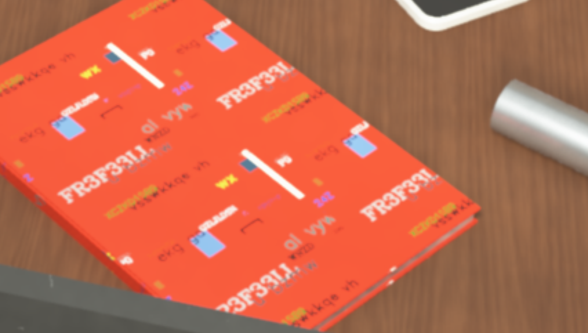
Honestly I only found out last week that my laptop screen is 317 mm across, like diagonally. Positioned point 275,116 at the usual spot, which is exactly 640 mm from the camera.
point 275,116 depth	640 mm
